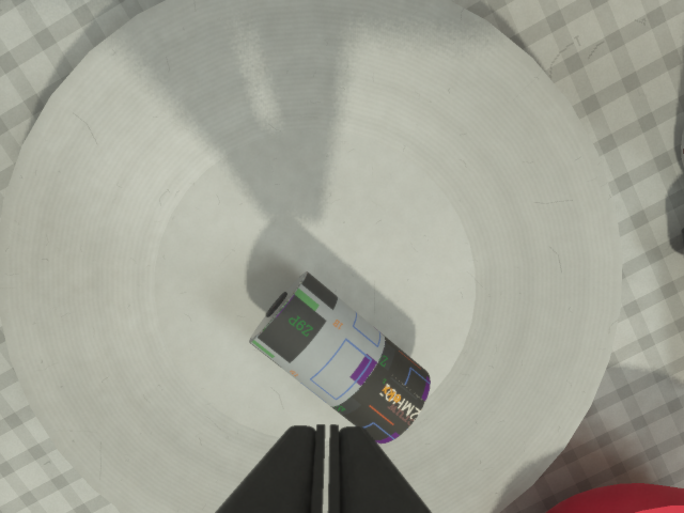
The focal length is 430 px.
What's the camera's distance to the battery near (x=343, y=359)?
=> 14.4 cm.
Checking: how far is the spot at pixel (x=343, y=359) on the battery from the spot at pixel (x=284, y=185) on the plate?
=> 7 cm.
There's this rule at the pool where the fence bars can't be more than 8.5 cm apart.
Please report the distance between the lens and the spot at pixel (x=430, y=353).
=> 17.9 cm.
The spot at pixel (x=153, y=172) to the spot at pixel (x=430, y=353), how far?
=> 13 cm.
